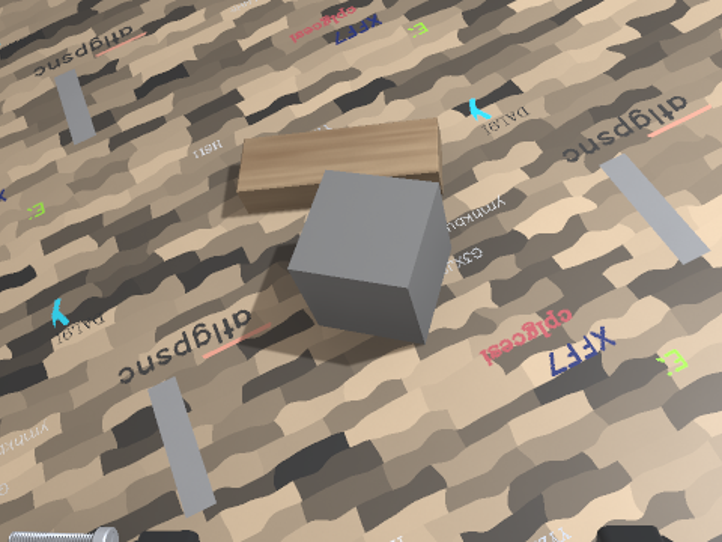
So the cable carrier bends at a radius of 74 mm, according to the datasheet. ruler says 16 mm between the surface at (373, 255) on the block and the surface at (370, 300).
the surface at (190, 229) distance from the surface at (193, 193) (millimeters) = 19
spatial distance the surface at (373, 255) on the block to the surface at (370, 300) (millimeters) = 16
